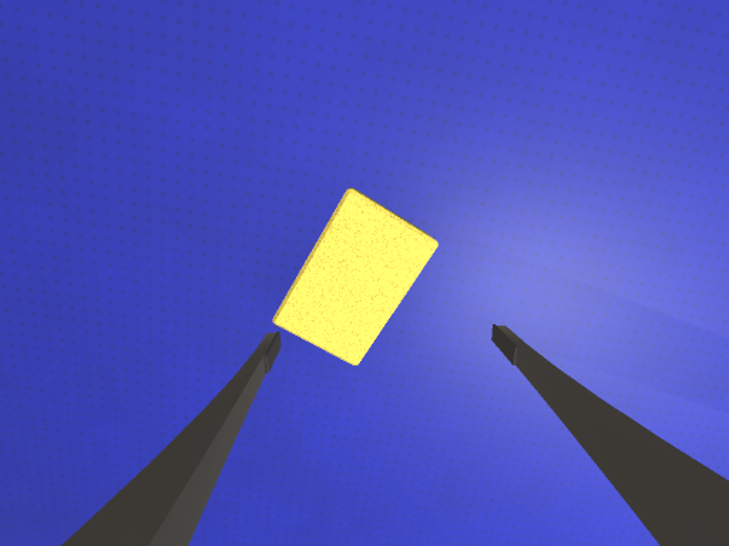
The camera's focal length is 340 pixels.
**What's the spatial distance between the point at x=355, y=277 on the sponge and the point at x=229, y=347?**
106 millimetres

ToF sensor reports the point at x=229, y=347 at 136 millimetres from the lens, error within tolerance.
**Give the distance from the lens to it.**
136 millimetres

